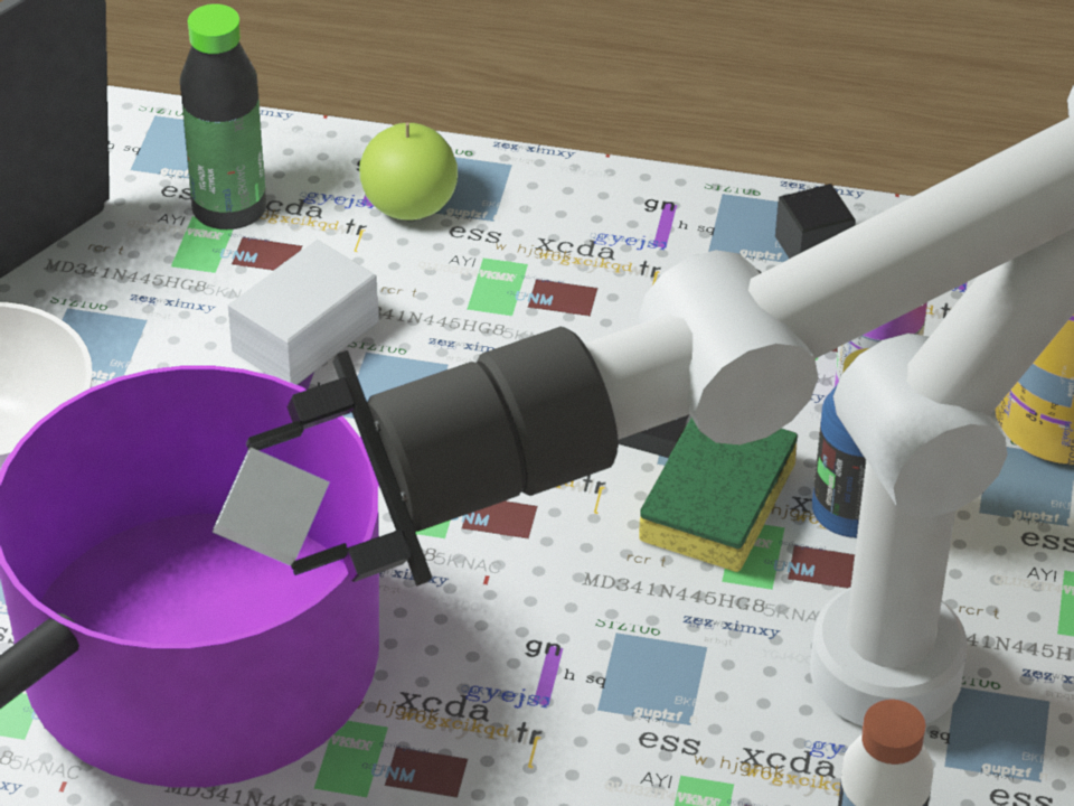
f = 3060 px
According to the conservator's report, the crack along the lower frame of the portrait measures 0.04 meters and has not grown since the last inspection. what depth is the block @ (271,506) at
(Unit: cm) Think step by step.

Physical size ≈ 3.8 cm
Edge pixels: (232, 490), (310, 524)
Size in pixels = √((310 - 232)² + (524 - 490)²) = 85 px
Depth = focal length · physical size / size in pixels = 3060 · 3.8 / 85 = 136.8 cm
